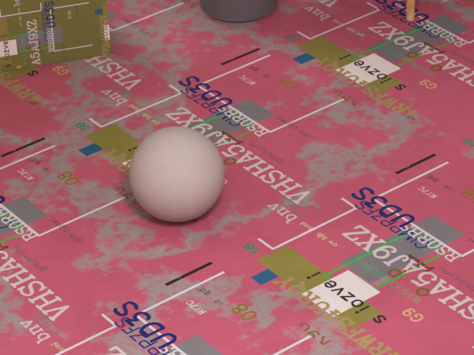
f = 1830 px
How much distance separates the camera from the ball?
124 cm

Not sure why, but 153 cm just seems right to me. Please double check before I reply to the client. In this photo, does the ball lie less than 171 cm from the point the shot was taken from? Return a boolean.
True

